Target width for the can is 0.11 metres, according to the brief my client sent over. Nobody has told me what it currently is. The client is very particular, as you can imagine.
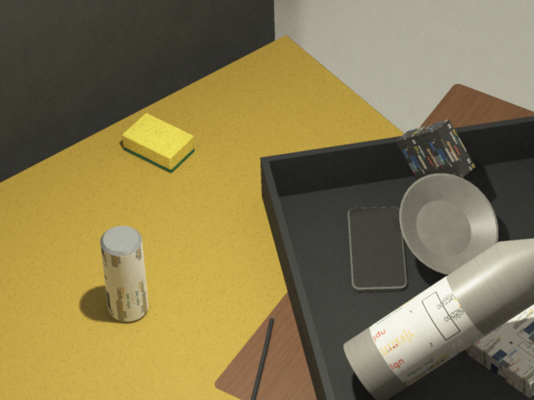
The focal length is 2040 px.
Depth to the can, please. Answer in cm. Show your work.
Actual span ≈ 5.2 cm
Endpoints: (104, 276), (144, 271)
Apparent span = sqrt((144 - 104)^2 + (276 - 271)^2) = 40 px
Distance from the camera = focal length * actual span / apparent span = 2040 * 5.2 / 40 = 265.2 cm
